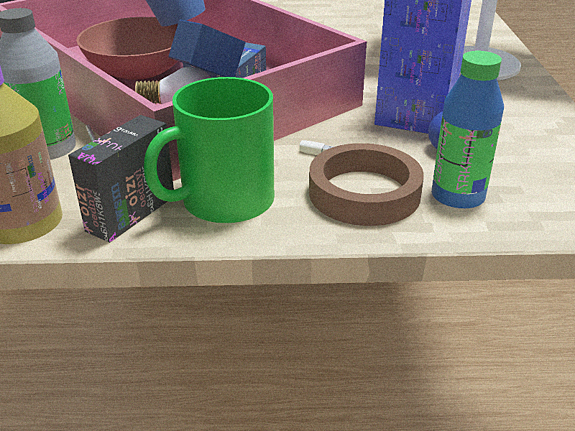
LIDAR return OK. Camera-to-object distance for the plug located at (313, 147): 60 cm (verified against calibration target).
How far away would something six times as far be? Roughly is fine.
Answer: 360 cm
